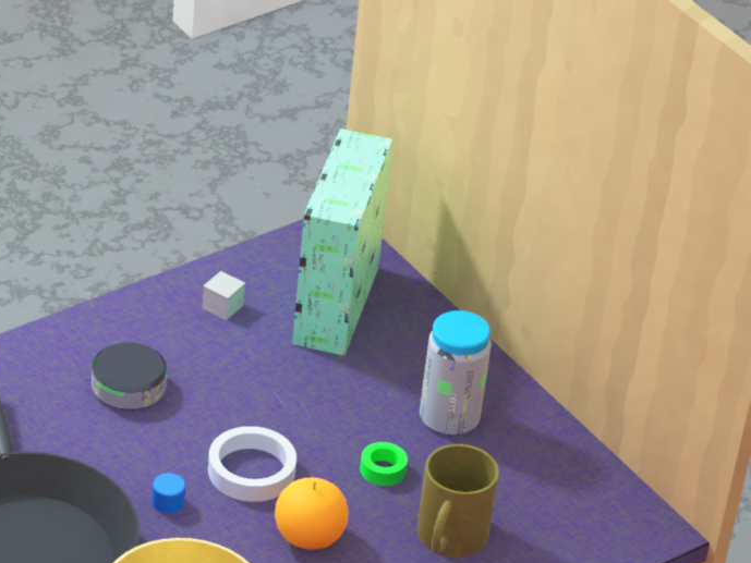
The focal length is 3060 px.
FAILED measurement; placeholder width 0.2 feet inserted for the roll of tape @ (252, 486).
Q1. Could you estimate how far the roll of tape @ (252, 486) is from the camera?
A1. 11 feet

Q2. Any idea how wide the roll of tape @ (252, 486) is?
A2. 0.3 feet

